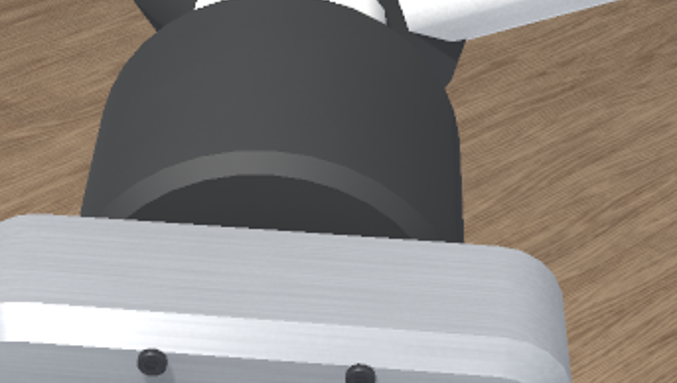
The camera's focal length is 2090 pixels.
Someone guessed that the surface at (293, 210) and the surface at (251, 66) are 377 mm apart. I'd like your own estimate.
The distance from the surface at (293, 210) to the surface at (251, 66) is 35 mm.
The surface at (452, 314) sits 346 mm from the camera.
